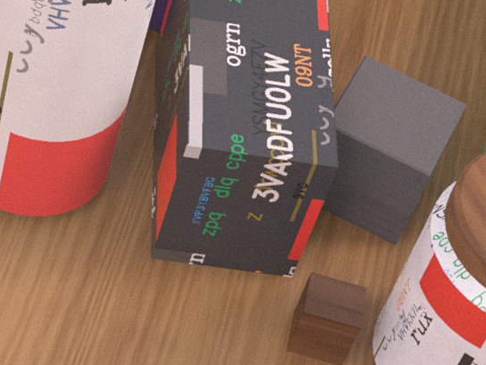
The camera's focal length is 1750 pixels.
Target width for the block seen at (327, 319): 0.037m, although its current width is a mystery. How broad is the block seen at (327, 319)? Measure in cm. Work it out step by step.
Depth ≈ 69.6 cm
Edge pixels: (295, 310), (360, 328)
Apparent span = √((360 - 295)² + (328 - 310)²) = 67 px
True span = depth · apparent span / focal length = 69.6 · 67 / 1750 = 2.7 cm
